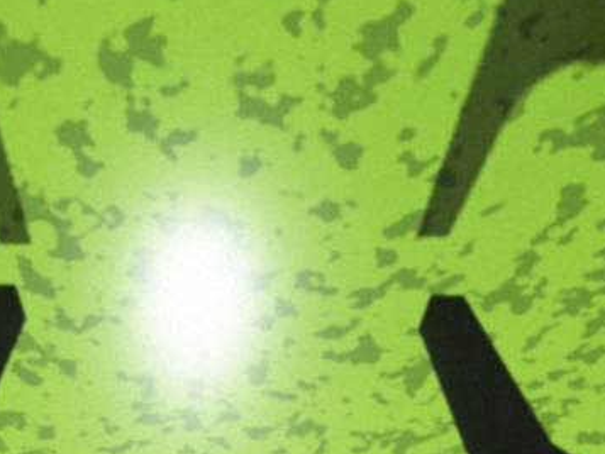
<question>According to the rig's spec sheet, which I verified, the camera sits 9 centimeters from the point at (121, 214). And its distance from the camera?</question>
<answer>9 centimeters</answer>
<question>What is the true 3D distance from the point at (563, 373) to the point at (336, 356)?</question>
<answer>5.6 centimeters</answer>
